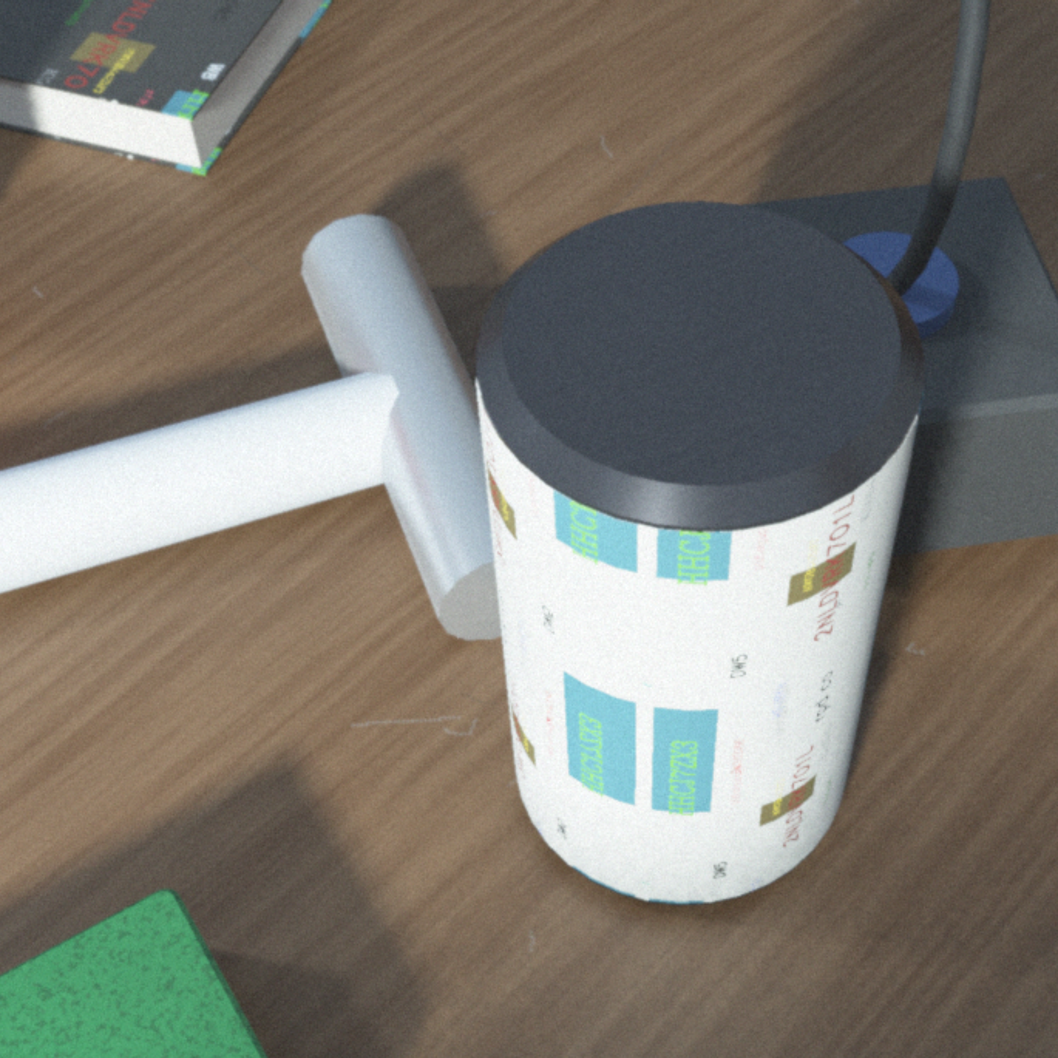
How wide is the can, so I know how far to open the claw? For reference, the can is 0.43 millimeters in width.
0.43 millimeters can't be right. It looks like about 63 millimeters.

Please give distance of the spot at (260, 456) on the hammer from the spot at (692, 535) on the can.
I get 159 millimeters.

